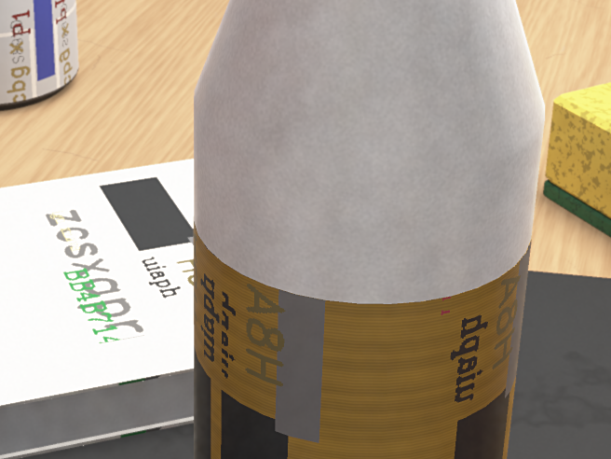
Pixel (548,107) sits 59.8 centimetres from the camera.
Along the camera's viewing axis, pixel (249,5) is 24.1 centimetres out.
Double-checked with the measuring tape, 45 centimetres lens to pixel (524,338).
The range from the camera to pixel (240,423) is 26.6 centimetres.
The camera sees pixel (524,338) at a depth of 45 centimetres.
